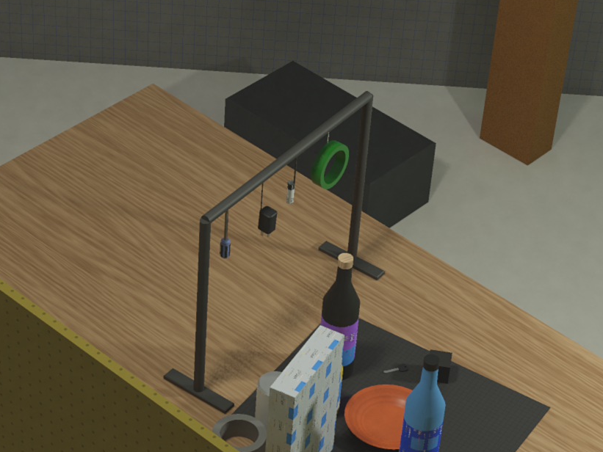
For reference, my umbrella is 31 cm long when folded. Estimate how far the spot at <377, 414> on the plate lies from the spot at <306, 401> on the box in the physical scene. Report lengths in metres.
Around 0.37 m.
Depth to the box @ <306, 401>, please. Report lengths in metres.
Around 3.64 m.
